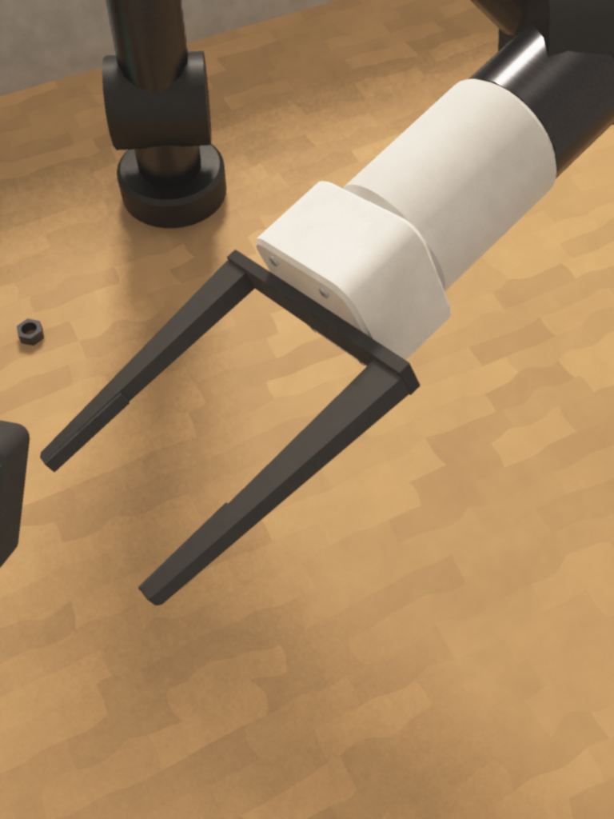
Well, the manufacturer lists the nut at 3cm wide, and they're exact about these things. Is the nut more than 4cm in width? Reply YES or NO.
NO

